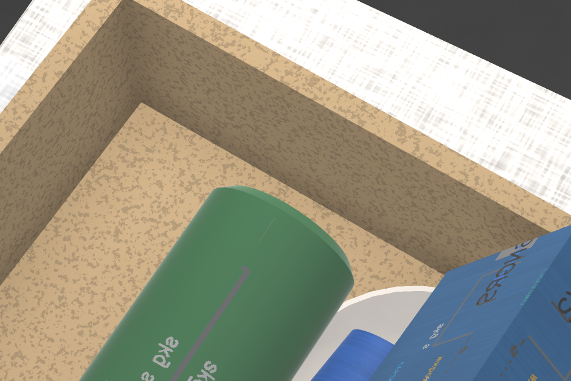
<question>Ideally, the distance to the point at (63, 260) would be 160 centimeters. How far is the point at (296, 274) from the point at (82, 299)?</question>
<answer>21 centimeters.</answer>
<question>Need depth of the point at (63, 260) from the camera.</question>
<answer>119 centimeters.</answer>
